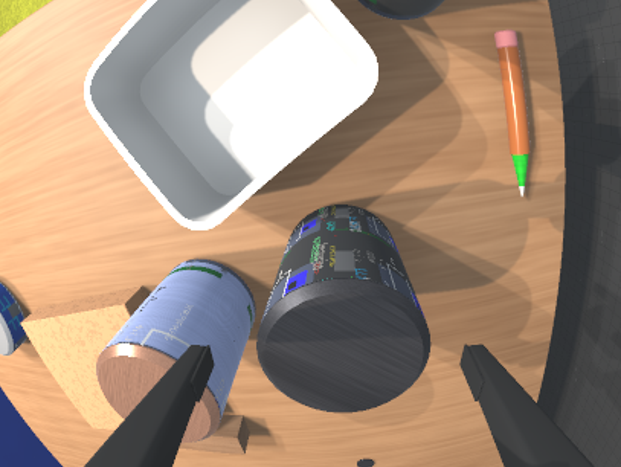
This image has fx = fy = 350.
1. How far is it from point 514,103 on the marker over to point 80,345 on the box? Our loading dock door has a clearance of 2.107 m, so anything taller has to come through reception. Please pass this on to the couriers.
0.383 m
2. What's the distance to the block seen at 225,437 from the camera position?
0.282 m
